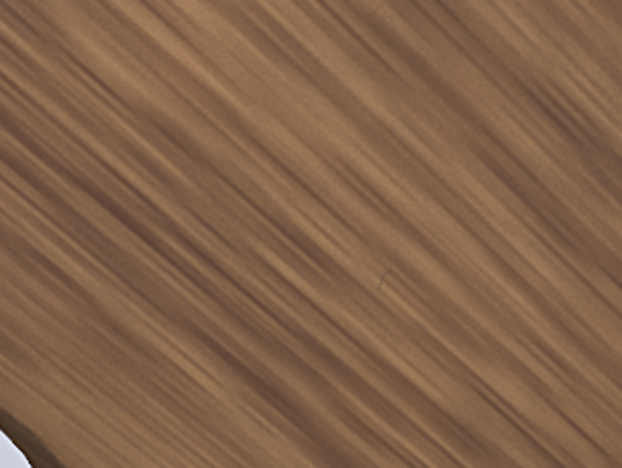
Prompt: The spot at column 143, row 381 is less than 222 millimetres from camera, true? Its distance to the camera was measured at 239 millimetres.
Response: no

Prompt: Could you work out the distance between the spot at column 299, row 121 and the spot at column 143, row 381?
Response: It comes to 76 millimetres.

